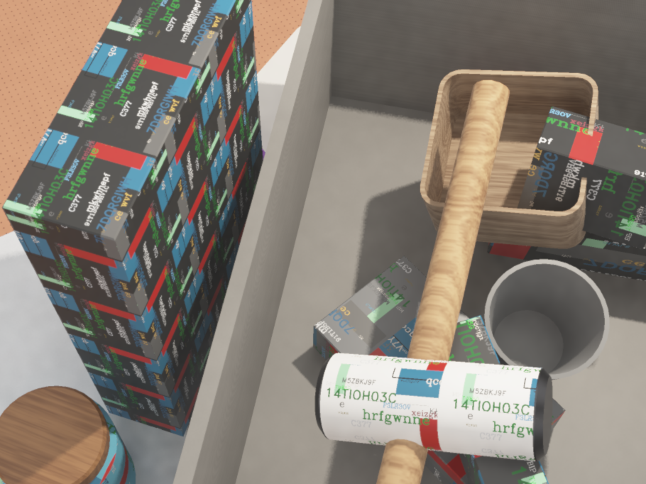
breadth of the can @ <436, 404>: 5.1 centimetres.
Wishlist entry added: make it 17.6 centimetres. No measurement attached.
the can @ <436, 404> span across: 5.1 centimetres.
